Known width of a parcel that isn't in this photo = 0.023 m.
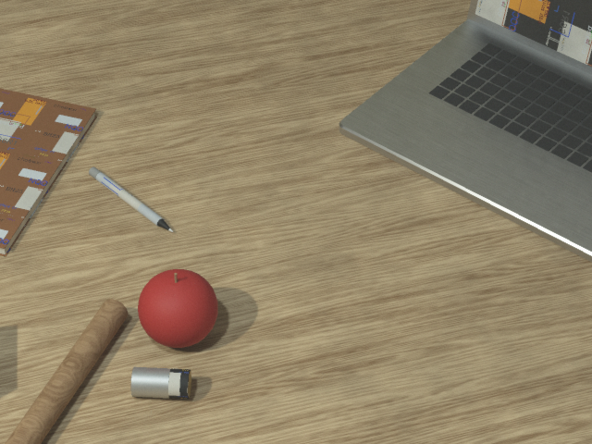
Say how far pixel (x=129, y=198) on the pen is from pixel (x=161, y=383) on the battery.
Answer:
0.26 m.
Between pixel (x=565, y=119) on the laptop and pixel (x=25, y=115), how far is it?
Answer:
0.56 m.
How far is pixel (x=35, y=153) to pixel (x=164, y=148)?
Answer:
0.13 m.
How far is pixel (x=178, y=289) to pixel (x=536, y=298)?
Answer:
0.34 m.
